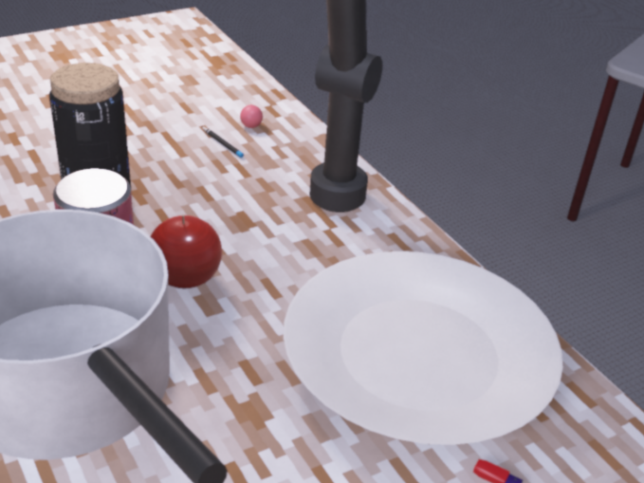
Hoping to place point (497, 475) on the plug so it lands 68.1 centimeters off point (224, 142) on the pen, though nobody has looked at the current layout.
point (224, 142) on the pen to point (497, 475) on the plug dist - 58.5 centimeters
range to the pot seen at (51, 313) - 84.7 centimeters
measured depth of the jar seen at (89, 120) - 91.7 centimeters
